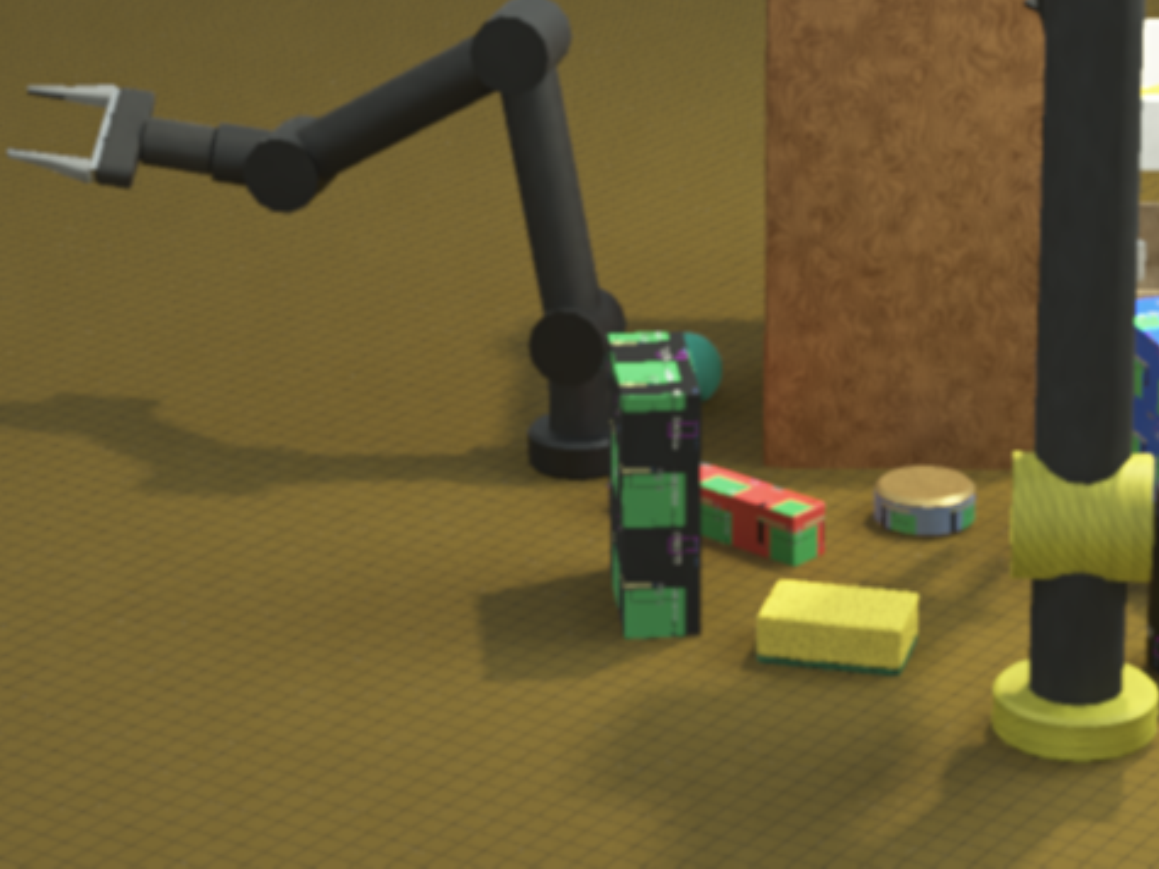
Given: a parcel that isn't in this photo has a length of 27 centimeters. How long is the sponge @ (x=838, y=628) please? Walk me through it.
Distance from the camera ≈ 295.9 cm
Opposite edges: (757, 620), (915, 635)
Apparent span = sqrt((915 - 757)^2 + (635 - 620)^2) = 159 px
Focal length ≈ 3820 px
Physical span = distance from the camera * apparent span / focal length = 295.9 * 159 / 3820 = 12.3 cm
